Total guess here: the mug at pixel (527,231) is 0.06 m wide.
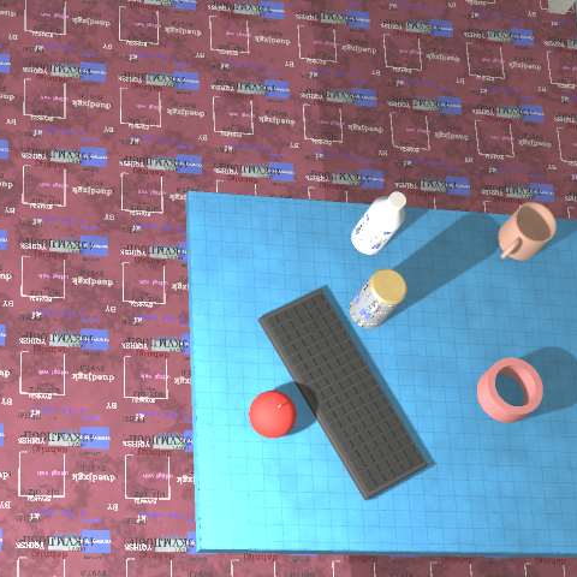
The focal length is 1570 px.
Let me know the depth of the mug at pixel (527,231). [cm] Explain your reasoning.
Physical span ~ 7.6 cm
Endpoints: (510, 218), (539, 248)
Span in the image = sqrt((539 - 510)**2 + (248 - 218)**2) = 42 px
Depth = focal length * physical span / span in the image = 1570 * 7.6 / 42 = 284.1 cm
